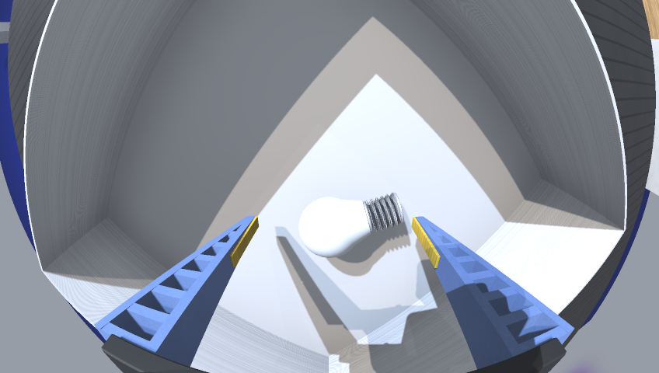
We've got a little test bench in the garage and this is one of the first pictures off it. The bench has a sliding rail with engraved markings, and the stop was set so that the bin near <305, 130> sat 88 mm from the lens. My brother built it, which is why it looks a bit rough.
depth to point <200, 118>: 85 mm
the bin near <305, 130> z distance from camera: 88 mm
